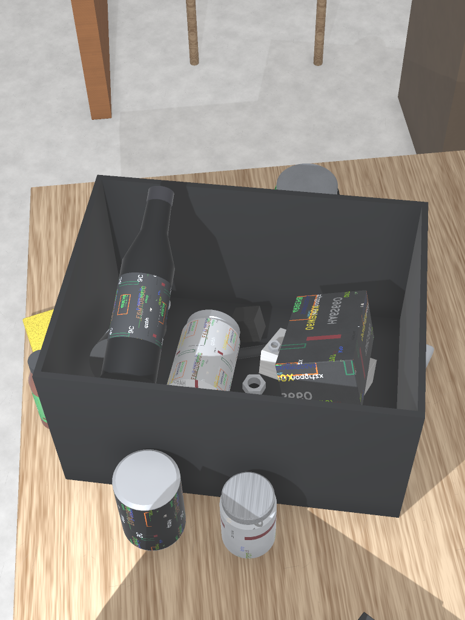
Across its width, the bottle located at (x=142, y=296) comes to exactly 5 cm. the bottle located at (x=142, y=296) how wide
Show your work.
Real size ≈ 5.0 cm (as stated)
So the width is 5.0 cm.
